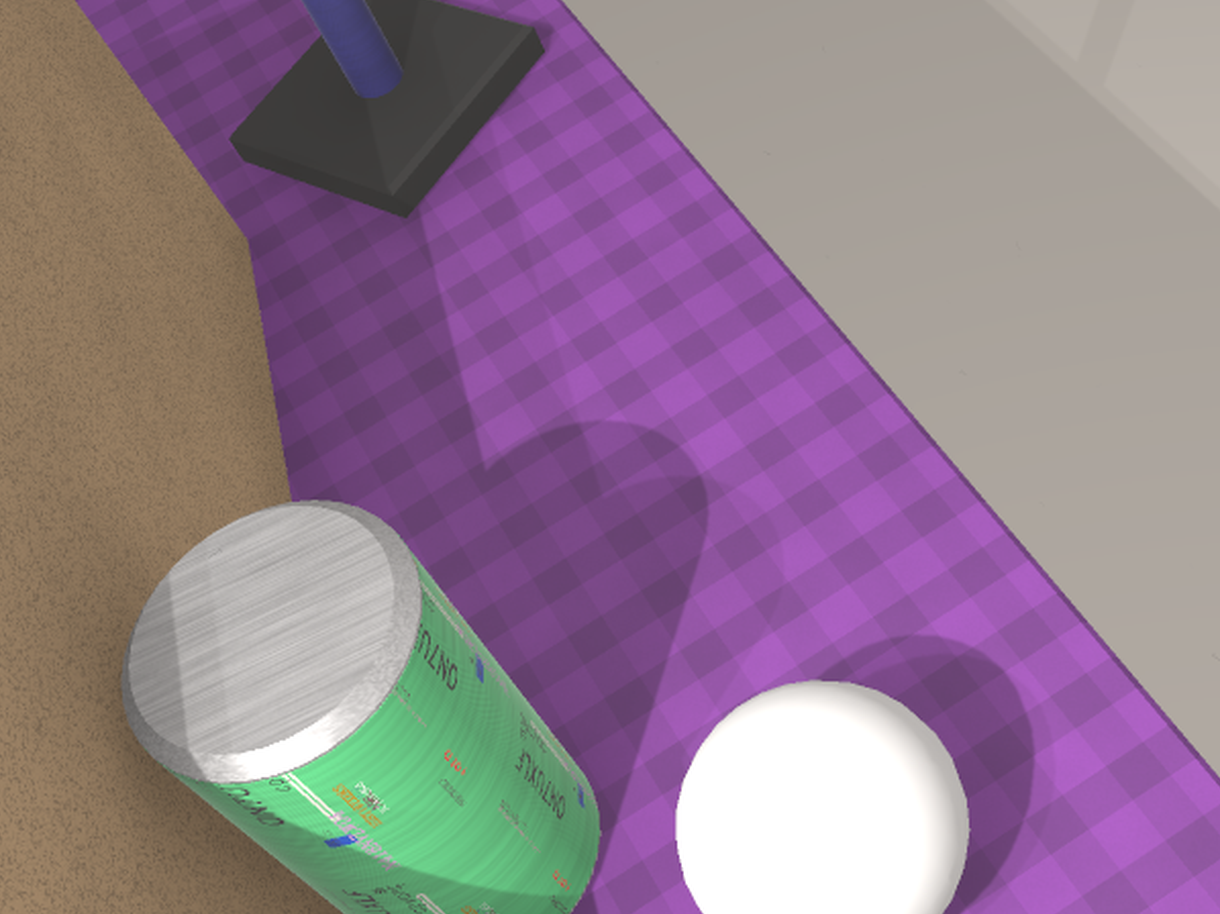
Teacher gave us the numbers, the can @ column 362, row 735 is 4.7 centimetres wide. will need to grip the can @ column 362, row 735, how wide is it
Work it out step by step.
Actual span ≈ 4.7 cm (as stated)
There's nothing to calculate: the width is 4.7 cm.
